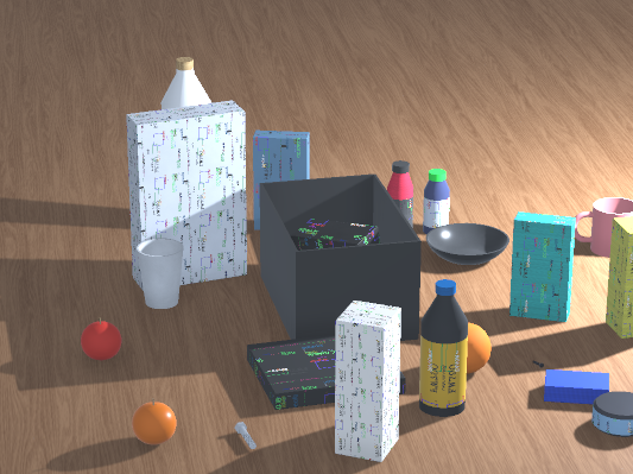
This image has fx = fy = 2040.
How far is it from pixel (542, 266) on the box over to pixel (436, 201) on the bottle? 0.38 m
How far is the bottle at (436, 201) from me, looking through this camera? 3.61 m
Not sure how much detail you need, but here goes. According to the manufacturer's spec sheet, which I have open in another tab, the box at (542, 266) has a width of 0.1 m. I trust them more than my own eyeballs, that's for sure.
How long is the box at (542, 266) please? 0.19 m
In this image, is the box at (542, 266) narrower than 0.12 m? Yes
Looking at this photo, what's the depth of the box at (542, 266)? 3.46 m
